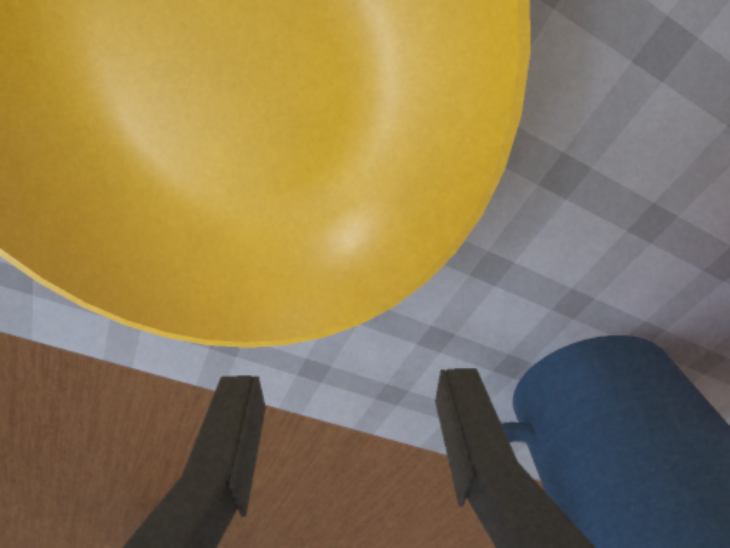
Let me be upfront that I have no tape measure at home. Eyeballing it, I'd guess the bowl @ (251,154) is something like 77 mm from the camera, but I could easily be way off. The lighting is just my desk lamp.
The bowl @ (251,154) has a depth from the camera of 148 mm.
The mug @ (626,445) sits 165 mm from the camera.
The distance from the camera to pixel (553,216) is 169 mm.
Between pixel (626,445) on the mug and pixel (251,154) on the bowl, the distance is 191 mm.
